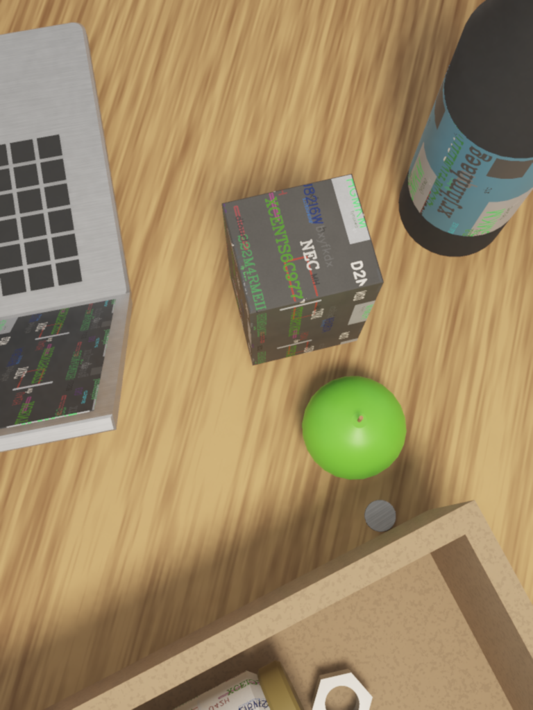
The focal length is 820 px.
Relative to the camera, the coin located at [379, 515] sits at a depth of 53.2 cm.
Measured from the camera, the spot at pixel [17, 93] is 58.9 cm away.
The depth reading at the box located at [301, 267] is 43.7 cm.
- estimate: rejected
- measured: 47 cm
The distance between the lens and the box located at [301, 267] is 47 cm.
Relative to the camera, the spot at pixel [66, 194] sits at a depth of 61.3 cm.
